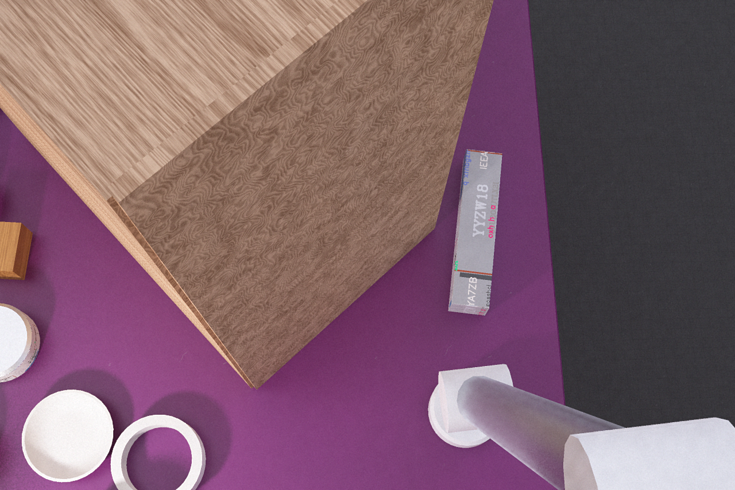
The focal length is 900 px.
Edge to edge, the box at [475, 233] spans 4.5 cm.
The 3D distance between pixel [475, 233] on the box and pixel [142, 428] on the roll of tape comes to 42.9 cm.
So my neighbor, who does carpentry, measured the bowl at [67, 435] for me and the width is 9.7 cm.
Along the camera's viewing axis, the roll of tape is 97.2 cm out.
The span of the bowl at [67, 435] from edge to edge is 9.7 cm.
